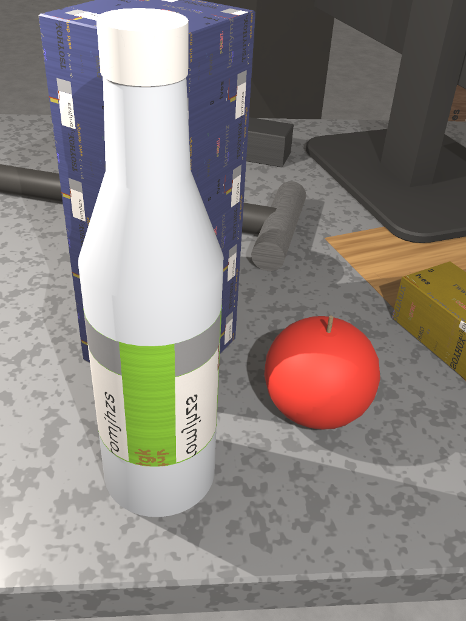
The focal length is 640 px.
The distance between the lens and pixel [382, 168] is 64.8 cm.
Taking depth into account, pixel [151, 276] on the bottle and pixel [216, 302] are 3.7 cm apart.
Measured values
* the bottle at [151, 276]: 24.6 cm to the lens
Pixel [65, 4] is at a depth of 418.5 cm.
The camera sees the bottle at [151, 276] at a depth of 24.6 cm.
